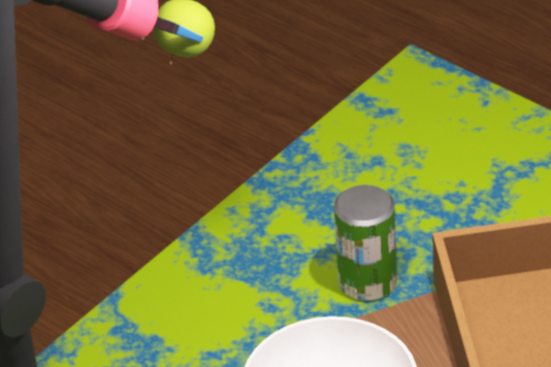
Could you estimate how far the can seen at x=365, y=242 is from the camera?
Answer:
About 269 cm
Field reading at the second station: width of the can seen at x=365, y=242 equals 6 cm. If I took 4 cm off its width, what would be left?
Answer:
2 cm
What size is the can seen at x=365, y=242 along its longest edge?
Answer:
About 12 cm
